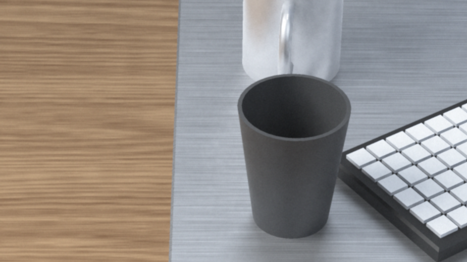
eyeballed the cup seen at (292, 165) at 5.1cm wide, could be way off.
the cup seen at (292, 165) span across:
6.9cm.
